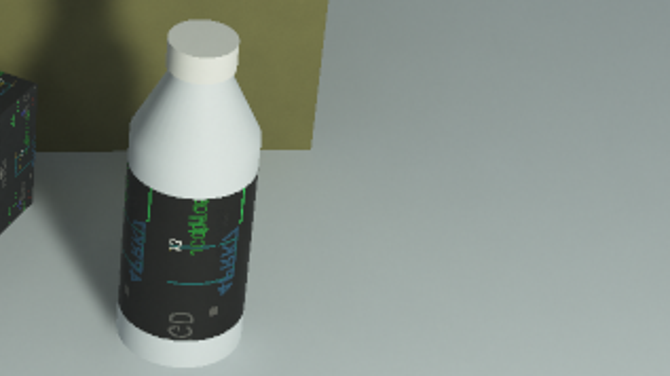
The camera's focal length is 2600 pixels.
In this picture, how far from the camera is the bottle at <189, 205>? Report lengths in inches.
43.2 inches
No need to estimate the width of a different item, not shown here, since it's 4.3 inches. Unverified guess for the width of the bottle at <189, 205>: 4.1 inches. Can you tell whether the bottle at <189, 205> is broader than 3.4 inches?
nope
